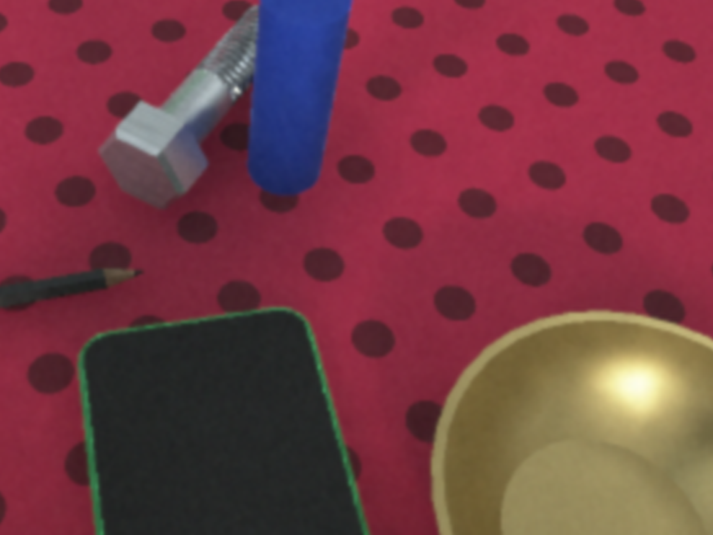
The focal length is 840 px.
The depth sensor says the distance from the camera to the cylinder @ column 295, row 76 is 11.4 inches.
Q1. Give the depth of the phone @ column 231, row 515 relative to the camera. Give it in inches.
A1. about 9.9 inches

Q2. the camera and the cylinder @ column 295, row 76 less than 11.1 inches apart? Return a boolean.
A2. false

